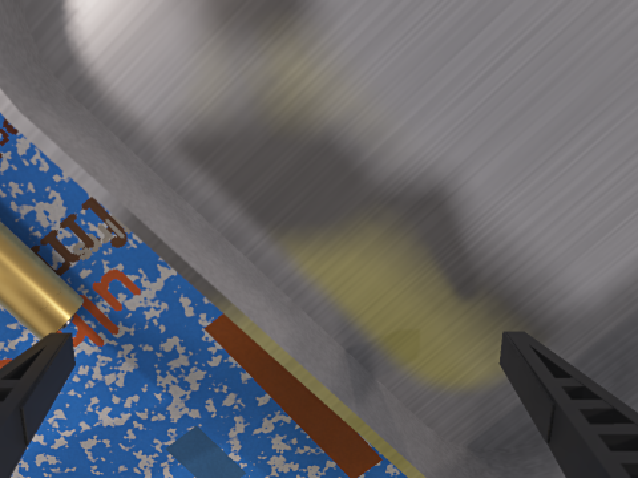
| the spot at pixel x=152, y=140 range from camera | 6.2 in |
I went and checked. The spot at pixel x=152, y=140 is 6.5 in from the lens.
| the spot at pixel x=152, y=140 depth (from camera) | 6.5 in |
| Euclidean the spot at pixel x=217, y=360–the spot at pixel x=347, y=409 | 2 in |
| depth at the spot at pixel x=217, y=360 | 7.5 in |
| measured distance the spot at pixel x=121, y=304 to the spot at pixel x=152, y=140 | 1.9 in |
